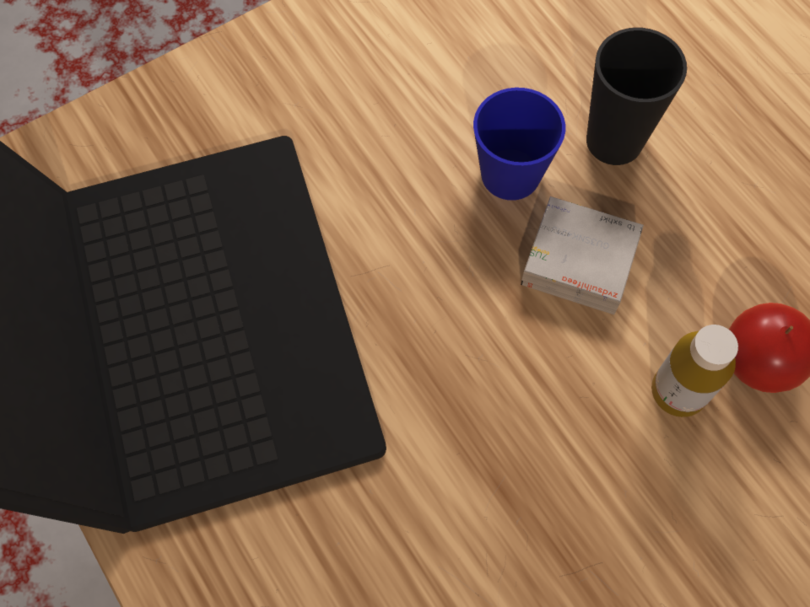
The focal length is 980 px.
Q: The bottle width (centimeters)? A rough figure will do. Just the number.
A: 4
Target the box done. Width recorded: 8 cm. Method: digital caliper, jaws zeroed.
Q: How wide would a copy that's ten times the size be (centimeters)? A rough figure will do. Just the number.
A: 80
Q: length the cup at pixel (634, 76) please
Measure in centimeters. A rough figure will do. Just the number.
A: 12
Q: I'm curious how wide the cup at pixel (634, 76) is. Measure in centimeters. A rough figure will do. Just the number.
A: 7
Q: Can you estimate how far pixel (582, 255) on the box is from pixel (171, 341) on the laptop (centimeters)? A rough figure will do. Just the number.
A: 34
